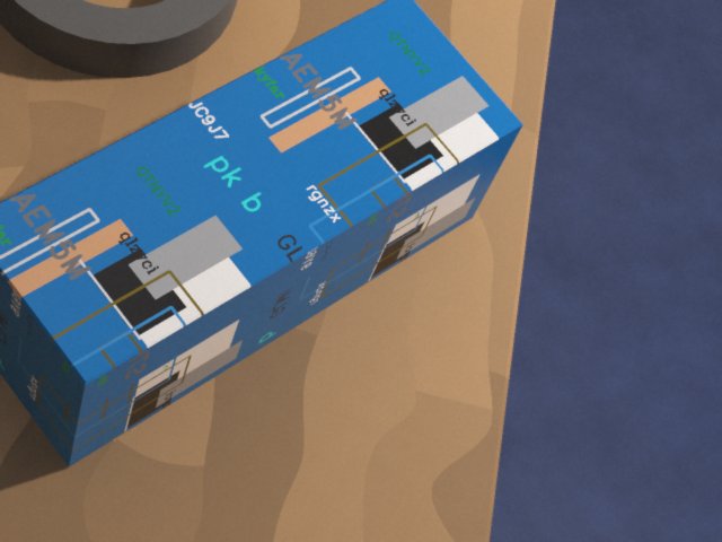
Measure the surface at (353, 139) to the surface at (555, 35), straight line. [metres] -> 1.409 m
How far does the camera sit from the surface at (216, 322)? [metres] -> 0.607 m
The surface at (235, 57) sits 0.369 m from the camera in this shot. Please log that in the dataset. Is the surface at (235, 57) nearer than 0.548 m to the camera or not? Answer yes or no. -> yes
